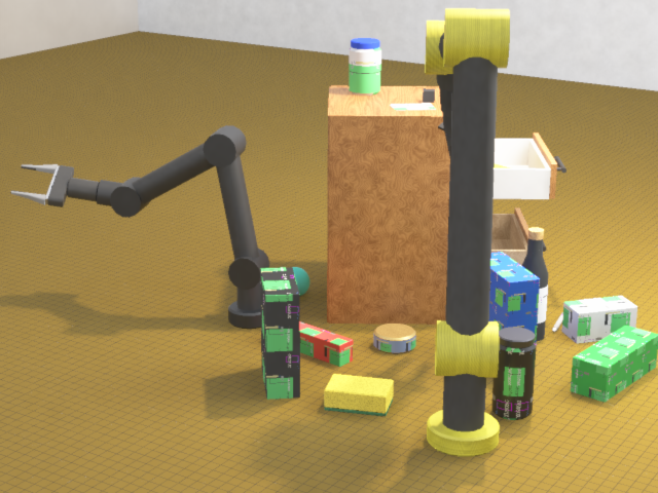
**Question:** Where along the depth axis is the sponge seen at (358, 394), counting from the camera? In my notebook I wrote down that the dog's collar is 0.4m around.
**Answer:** 2.27m

